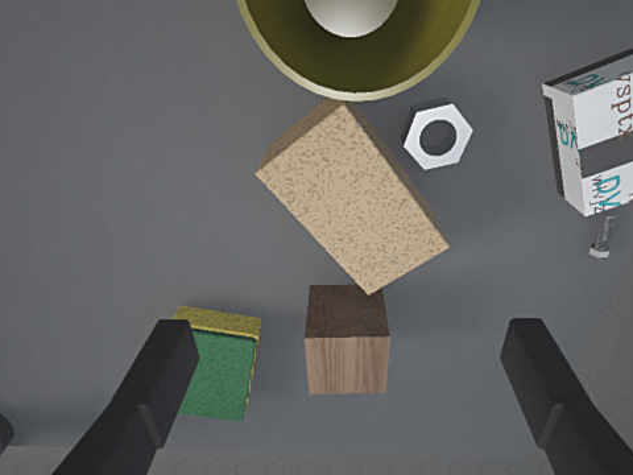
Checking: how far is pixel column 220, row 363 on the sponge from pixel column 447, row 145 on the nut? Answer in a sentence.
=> The segment joining pixel column 220, row 363 on the sponge and pixel column 447, row 145 on the nut has a length of 25.8cm.
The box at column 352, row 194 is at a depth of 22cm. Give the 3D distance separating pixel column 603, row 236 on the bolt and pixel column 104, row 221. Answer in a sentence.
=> The 3D distance between pixel column 603, row 236 on the bolt and pixel column 104, row 221 comes to 36.8cm.
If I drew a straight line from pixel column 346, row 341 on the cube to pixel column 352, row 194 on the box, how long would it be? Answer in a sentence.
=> A string stretched from pixel column 346, row 341 on the cube to pixel column 352, row 194 on the box would measure 10.8cm.
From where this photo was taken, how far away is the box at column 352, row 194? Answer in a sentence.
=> The box at column 352, row 194 is at a depth of 22cm.
